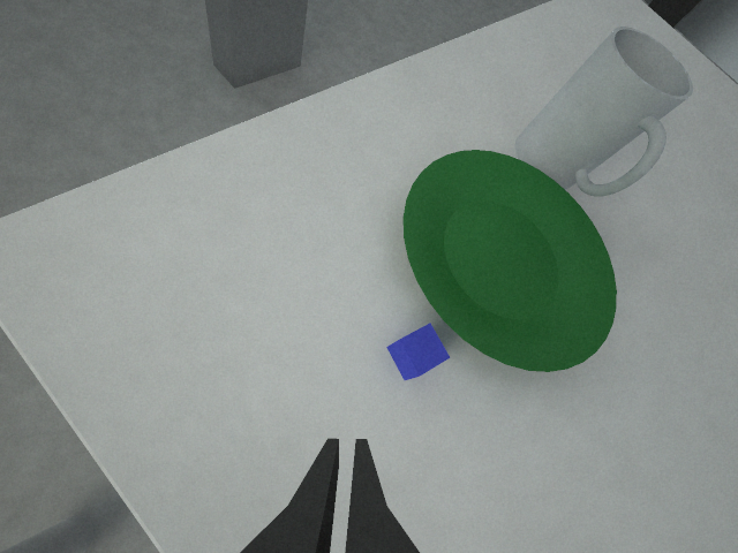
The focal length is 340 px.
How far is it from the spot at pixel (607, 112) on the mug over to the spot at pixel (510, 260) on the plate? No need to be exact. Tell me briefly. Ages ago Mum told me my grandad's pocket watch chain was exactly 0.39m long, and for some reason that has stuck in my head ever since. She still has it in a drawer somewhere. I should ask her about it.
Looks like 0.13m.

